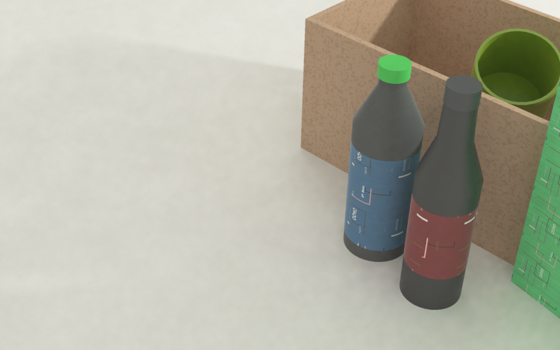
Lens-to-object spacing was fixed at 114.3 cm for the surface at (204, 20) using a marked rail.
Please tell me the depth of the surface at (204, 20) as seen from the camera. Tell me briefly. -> Seen from the camera, the surface at (204, 20) lies at a depth of 114.3 cm.
